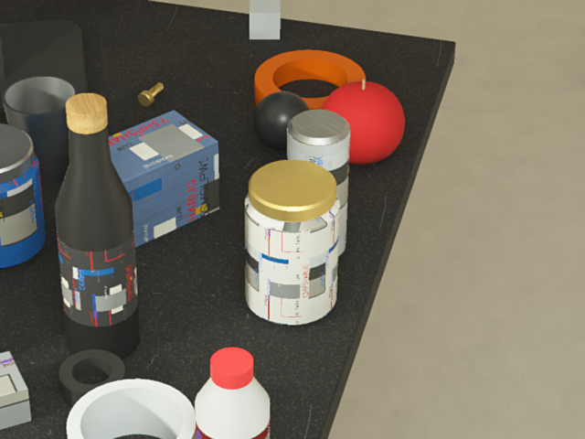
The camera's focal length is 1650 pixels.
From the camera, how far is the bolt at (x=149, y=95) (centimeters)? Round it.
~165 centimeters.
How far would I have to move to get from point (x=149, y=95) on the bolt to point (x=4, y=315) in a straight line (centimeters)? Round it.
~35 centimeters.
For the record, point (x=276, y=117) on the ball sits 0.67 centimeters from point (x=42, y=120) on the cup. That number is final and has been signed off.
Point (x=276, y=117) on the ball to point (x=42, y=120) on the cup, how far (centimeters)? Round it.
It looks closer to 22 centimeters, so I'd double-check that 0.67 centimeters.
